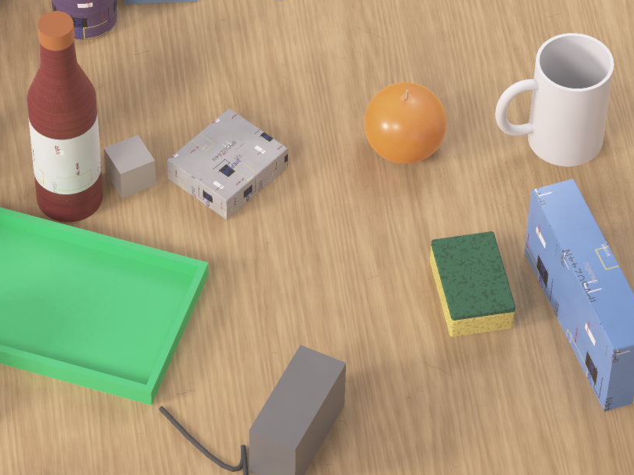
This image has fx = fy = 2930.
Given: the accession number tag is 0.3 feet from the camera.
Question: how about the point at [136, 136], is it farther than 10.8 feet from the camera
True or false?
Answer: false

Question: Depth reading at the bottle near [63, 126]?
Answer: approx. 8.3 feet

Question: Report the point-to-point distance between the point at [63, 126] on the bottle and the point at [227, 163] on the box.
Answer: approx. 0.6 feet

